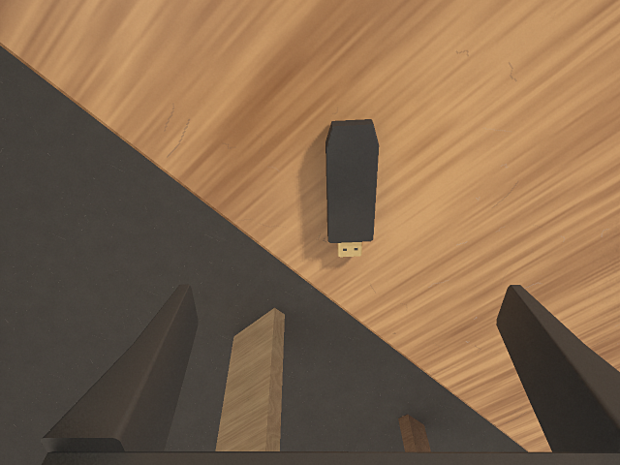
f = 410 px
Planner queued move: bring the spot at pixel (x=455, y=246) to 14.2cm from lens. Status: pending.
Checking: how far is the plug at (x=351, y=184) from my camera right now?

11.8cm.

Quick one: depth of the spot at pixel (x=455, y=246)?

13.9cm.

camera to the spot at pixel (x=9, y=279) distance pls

122.5cm.

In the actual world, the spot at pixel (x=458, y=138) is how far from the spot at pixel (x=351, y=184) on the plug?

3.3cm.

